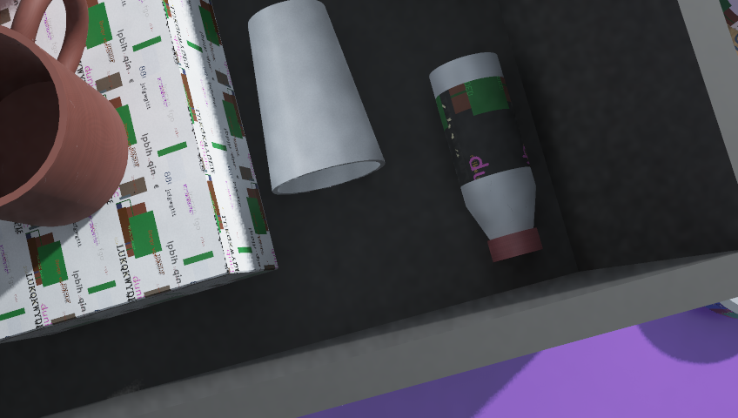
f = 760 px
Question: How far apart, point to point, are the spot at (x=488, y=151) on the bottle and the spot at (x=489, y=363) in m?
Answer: 0.205

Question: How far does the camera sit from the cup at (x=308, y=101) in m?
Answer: 0.414

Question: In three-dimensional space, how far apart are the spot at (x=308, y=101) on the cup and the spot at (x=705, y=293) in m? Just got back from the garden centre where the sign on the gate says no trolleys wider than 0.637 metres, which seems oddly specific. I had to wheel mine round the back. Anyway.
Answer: 0.236

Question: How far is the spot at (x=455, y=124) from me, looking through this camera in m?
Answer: 0.442

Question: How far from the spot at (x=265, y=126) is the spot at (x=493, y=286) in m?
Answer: 0.169

